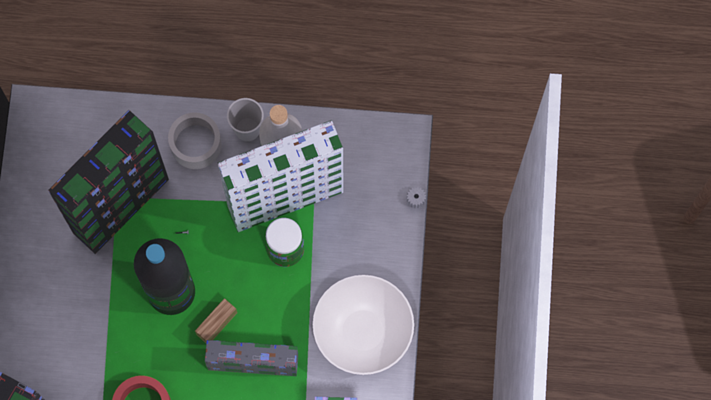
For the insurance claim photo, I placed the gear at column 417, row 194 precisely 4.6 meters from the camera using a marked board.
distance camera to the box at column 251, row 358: 4.4 meters
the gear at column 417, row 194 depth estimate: 4.6 meters
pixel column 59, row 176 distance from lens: 4.63 meters
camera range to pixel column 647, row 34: 5.81 meters
